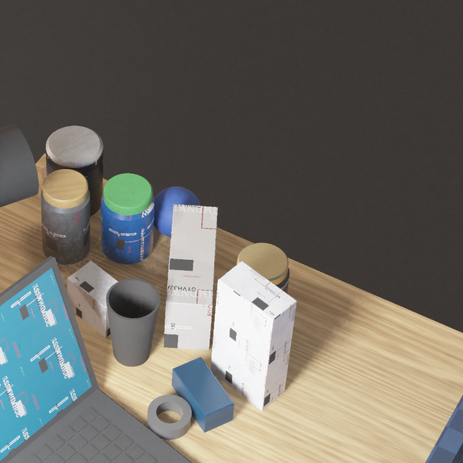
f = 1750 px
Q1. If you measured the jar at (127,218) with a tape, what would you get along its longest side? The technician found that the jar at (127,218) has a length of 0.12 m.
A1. 0.12 m.

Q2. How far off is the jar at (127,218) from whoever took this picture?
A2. Approximately 2.2 m.

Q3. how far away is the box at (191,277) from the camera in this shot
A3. Approximately 2.14 m.

